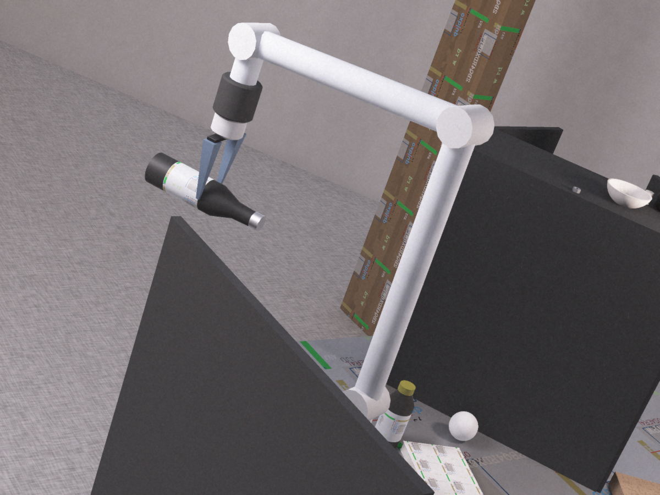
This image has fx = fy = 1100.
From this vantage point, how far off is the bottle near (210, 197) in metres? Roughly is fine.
1.9
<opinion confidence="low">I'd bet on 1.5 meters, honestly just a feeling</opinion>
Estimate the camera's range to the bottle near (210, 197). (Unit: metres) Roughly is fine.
1.9
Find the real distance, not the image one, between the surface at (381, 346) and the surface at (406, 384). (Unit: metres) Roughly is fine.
0.3
